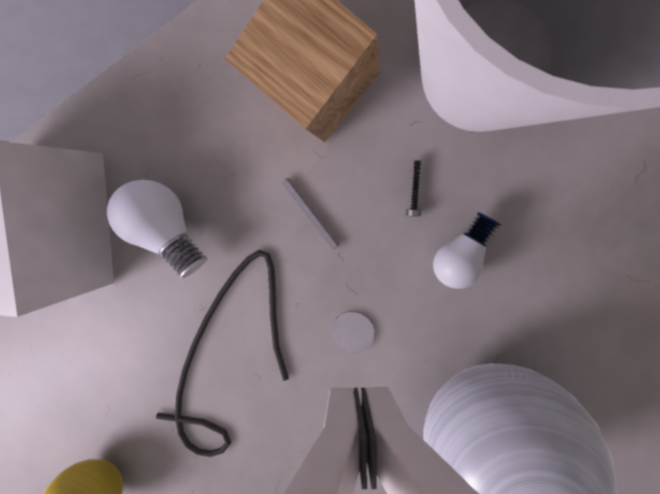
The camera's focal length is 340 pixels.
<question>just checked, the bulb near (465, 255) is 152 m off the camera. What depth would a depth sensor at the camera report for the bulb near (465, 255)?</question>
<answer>Roughly 152 millimetres. The 152 m figure must have the wrong number or unit.</answer>
